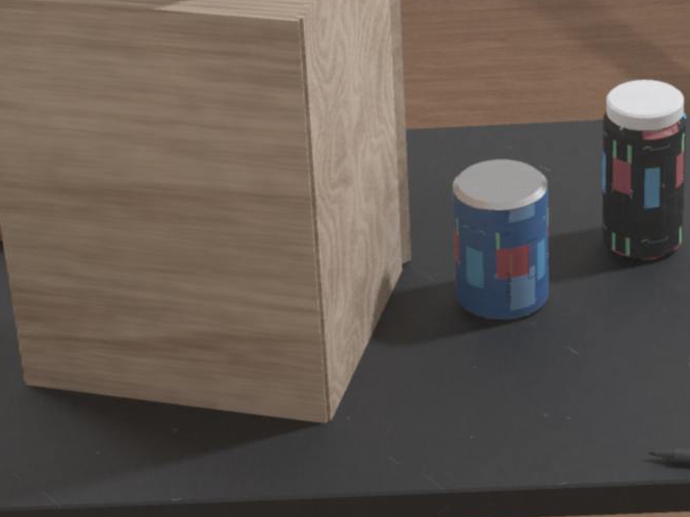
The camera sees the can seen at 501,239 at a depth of 1.83 meters.
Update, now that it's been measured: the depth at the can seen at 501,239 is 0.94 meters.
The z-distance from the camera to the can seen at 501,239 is 0.94 meters.
